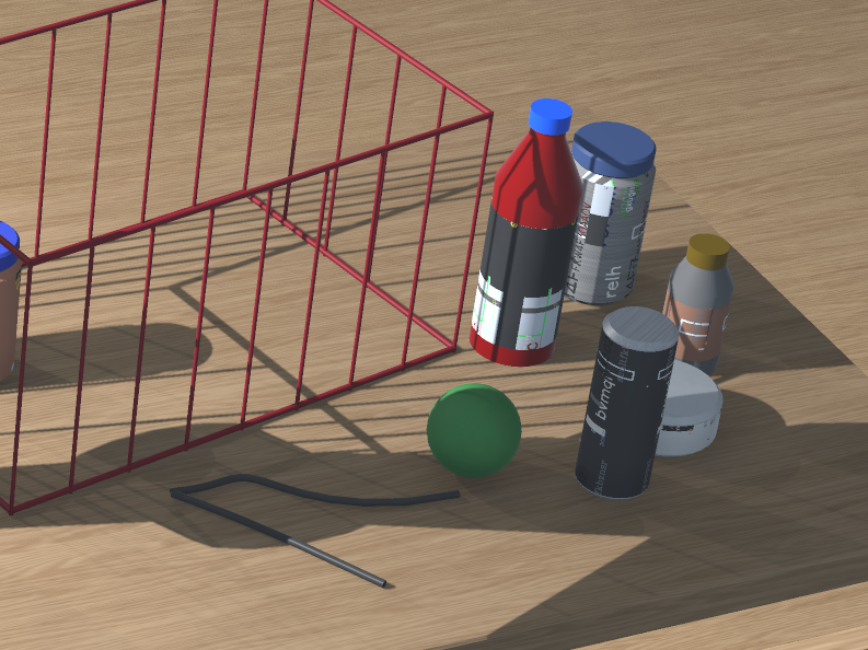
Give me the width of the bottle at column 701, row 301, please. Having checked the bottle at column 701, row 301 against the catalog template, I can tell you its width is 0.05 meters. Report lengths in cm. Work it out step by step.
Actual size = 5.0 cm (your figure)
No estimate is needed, so the answer is 5.0 cm.
